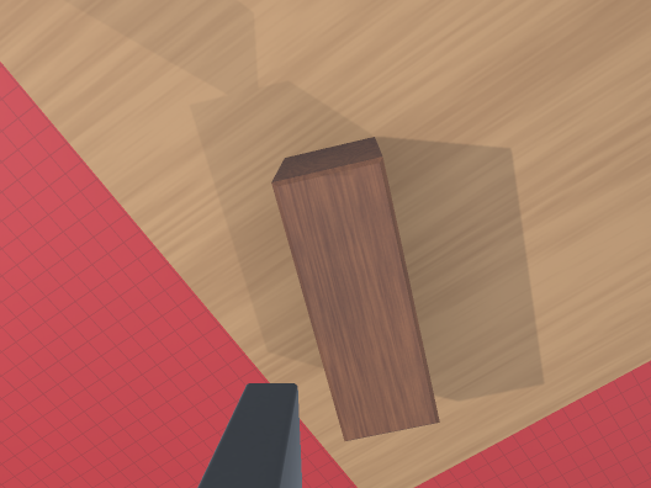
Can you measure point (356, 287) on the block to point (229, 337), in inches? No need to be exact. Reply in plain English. Estimated: 3 in.
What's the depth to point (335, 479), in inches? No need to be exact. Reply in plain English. The depth is 10 in.
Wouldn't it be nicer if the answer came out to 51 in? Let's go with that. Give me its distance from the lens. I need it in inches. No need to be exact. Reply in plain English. 10 in.
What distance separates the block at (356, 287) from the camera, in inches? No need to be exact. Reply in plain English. About 7 in from the camera.
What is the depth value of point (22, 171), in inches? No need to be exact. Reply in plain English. Its depth is about 8 in.
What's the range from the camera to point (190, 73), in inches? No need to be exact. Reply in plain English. It's roughly 8 in from the lens.
